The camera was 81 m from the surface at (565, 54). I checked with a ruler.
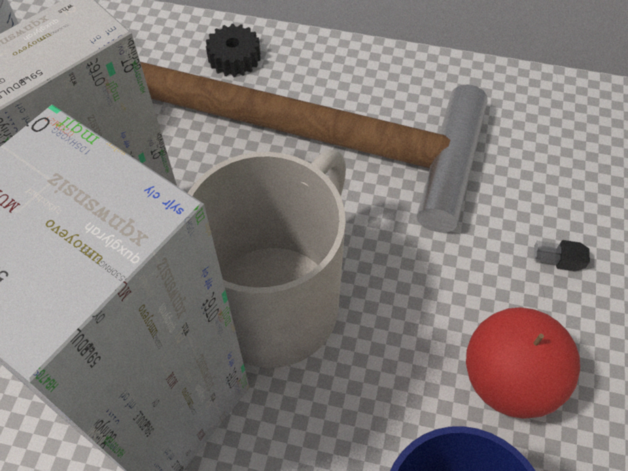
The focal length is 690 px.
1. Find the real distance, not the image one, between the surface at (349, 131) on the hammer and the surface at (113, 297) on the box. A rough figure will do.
~29 cm
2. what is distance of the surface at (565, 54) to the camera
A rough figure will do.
81 m can't be right. It looks like about 81 cm.
